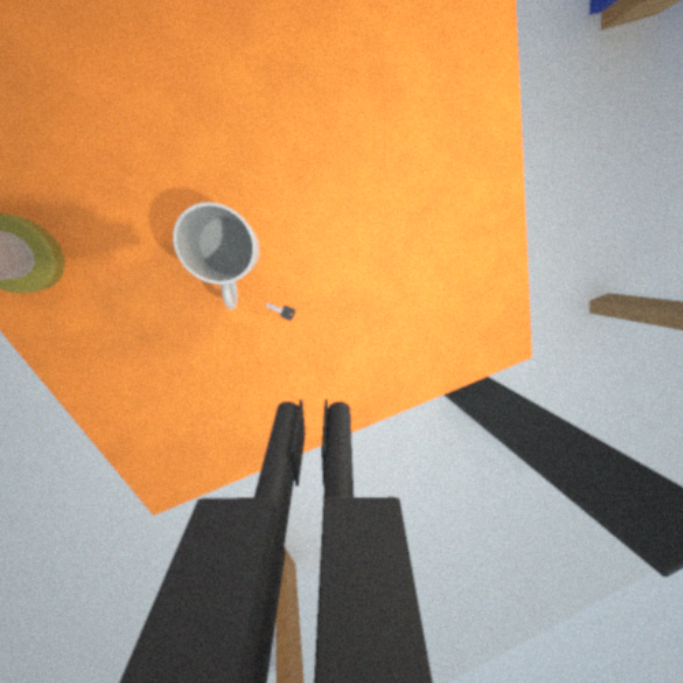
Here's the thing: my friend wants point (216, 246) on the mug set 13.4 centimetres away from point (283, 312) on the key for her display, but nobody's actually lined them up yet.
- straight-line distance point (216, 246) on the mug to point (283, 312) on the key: 12.8 centimetres
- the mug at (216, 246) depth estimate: 40 centimetres
